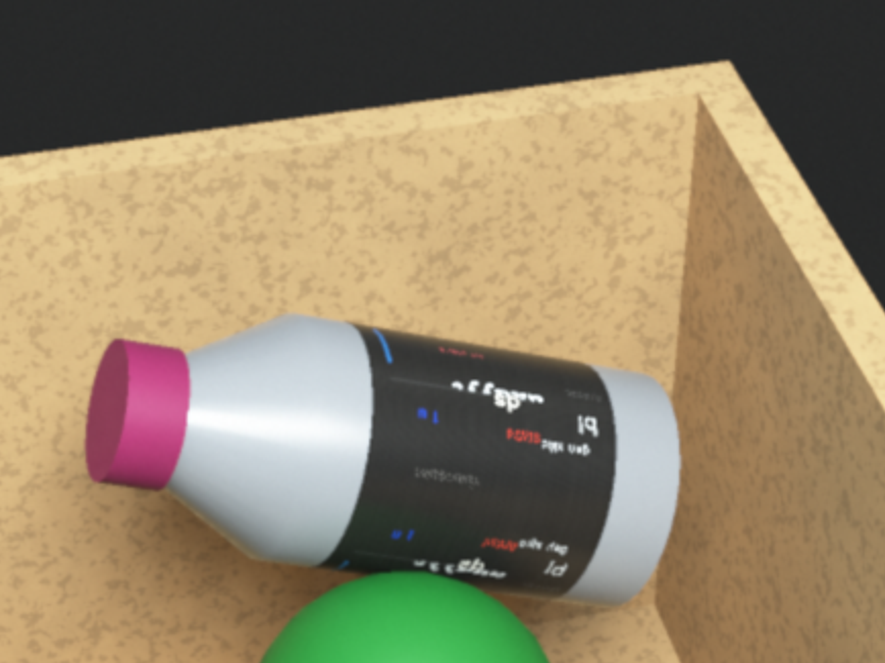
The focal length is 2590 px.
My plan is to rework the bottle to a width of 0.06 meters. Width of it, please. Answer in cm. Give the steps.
Depth ~ 54.0 cm
Endpoints: (364, 573), (400, 331)
Size in the image = sqrt((400 - 364)**2 + (573 - 331)**2) = 245 px
True size = depth * size in the image / focal length = 54.0 * 245 / 2590 = 5.1 cm
